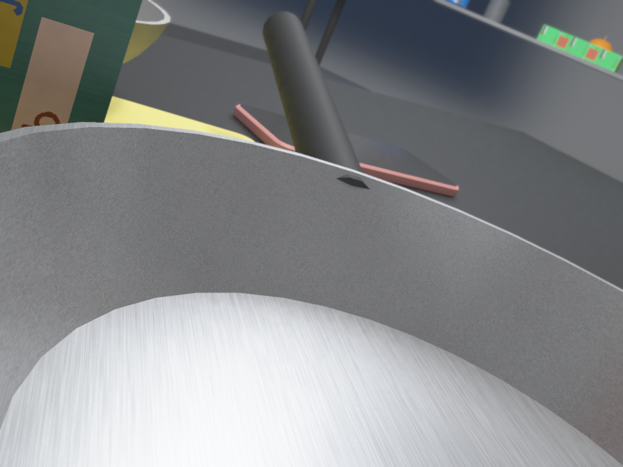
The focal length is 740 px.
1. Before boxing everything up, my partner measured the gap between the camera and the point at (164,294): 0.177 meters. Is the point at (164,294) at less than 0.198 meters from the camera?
yep
